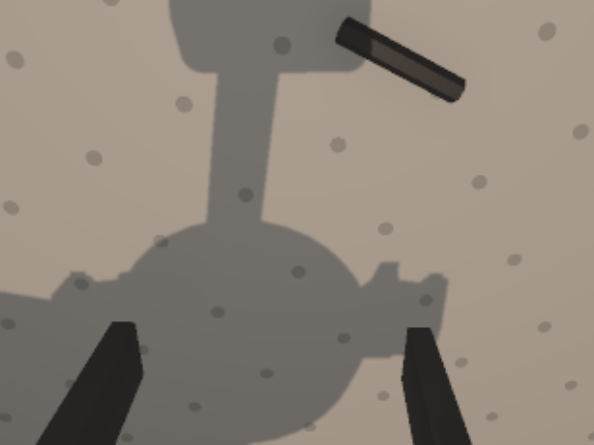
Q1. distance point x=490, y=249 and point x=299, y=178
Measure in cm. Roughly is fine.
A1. 6 cm

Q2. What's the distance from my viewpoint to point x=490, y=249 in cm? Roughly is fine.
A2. 17 cm

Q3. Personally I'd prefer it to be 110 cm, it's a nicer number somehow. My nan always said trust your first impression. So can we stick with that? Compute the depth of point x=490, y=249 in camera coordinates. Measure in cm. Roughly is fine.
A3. 17 cm

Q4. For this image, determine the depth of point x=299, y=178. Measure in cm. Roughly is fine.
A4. 16 cm

